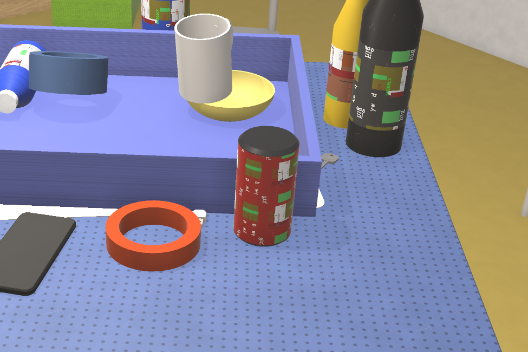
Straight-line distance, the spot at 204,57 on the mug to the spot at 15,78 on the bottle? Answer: I get 27.4 cm.
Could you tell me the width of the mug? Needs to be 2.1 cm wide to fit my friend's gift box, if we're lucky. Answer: Something like 7.2 cm.
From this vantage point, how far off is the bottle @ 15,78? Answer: Around 118.6 cm.
